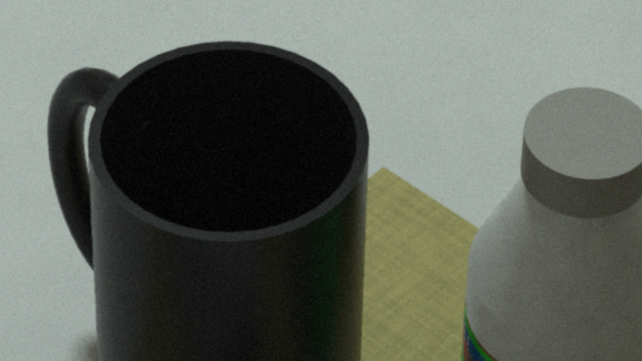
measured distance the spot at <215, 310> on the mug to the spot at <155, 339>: 23 mm
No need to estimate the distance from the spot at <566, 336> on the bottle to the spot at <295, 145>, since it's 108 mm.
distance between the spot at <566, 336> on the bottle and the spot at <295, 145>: 108 mm
